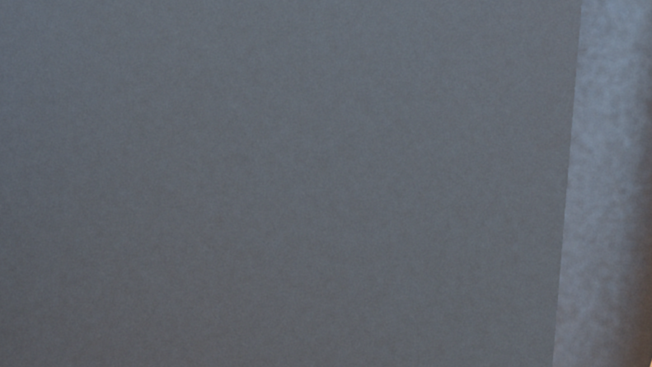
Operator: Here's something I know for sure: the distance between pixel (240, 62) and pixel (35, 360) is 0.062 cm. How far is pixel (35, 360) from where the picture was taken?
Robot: 0.307 m
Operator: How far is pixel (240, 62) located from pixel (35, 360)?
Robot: That 0.062 cm doesn't fit this picture. I'd estimate 0.062 m.
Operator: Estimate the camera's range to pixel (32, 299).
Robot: 0.302 m
